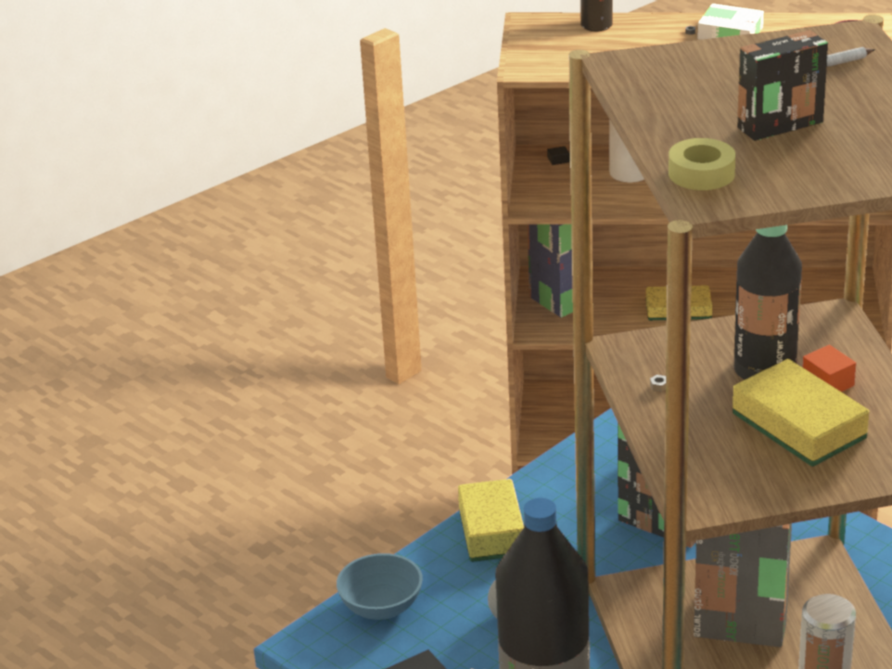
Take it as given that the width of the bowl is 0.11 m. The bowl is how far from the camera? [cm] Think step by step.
Real size ≈ 11.0 cm (from the question)
Opposite edges: (337, 586), (420, 586)
Size in the image = 420 − 337 = 83 px
Focal length ≈ 2110 px
Distance = focal length × real size / size in the image = 2110 × 11.0 / 83 = 279.6 cm
